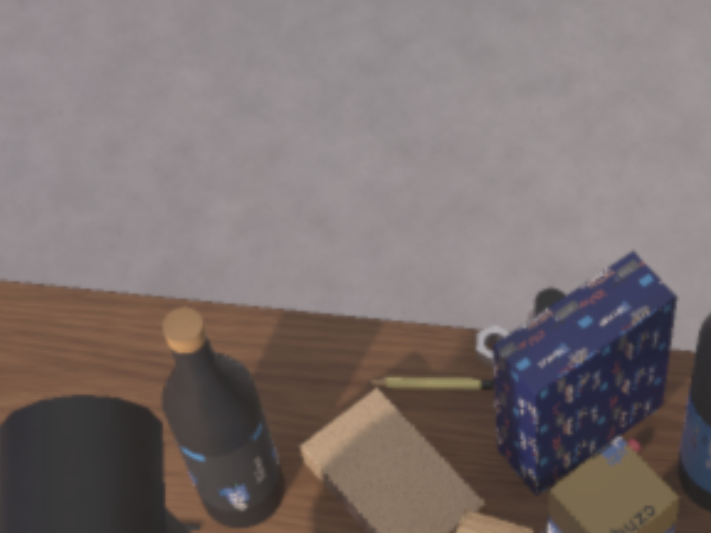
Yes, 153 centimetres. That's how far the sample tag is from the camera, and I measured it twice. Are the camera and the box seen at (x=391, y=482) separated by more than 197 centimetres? No.
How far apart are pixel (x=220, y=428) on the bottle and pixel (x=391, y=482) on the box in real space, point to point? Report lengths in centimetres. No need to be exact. 20 centimetres.
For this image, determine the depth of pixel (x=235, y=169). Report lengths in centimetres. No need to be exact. 265 centimetres.
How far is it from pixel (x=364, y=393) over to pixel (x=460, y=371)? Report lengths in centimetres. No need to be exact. 9 centimetres.
